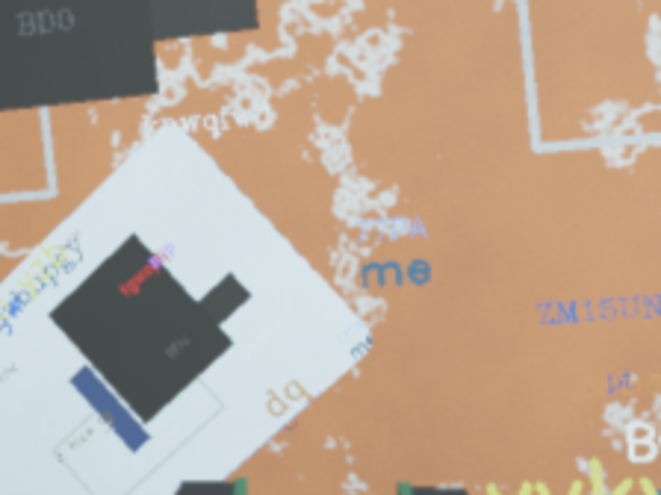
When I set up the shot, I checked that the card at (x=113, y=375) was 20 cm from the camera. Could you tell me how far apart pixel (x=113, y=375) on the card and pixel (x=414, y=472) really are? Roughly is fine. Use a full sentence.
The segment joining pixel (x=113, y=375) on the card and pixel (x=414, y=472) has a length of 5 cm.
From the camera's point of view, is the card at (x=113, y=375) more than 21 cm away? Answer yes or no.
No.
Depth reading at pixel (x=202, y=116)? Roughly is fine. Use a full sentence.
The distance between the lens and pixel (x=202, y=116) is 19 cm.
